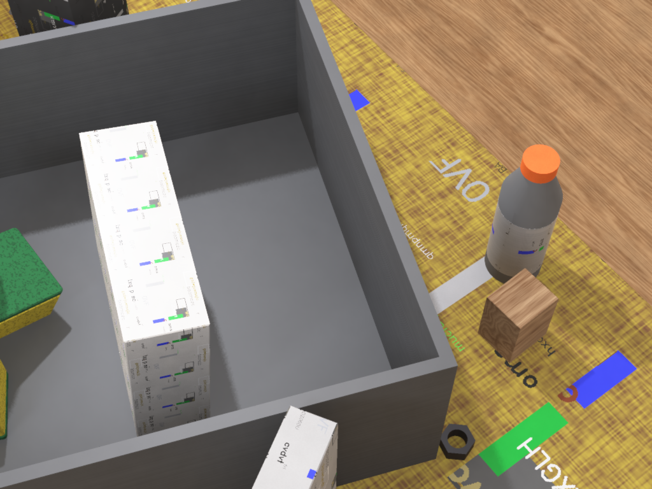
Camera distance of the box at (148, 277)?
788 mm
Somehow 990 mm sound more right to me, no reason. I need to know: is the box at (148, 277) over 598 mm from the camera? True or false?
true
